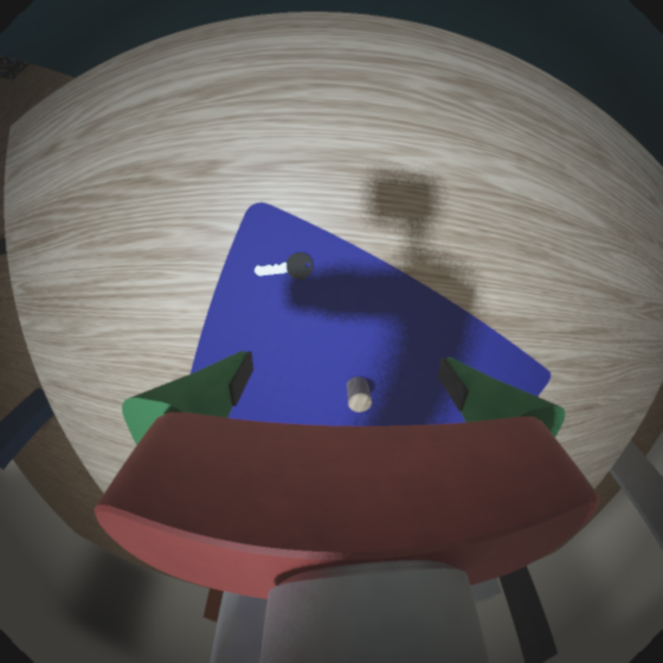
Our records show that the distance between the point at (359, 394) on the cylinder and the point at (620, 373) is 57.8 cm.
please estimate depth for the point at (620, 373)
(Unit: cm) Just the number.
34.6
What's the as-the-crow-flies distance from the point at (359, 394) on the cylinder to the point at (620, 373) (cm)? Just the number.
57.8
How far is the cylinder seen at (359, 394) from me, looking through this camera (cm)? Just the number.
29.2
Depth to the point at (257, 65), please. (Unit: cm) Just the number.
18.5
